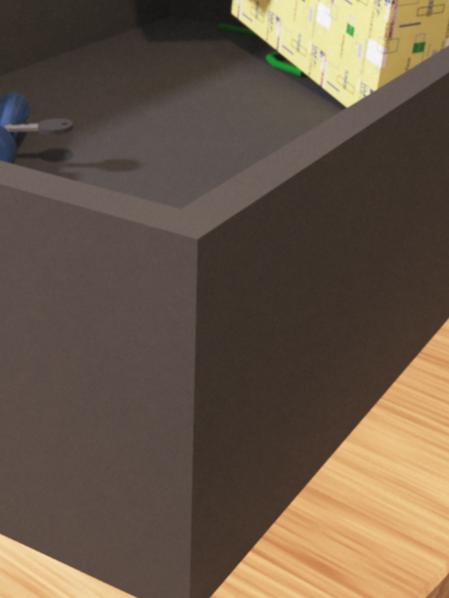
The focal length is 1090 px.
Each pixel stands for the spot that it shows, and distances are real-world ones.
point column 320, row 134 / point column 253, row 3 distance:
0.49m.
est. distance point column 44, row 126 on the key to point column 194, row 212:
0.345m.
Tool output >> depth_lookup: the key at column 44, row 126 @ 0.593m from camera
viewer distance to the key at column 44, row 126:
0.593m.
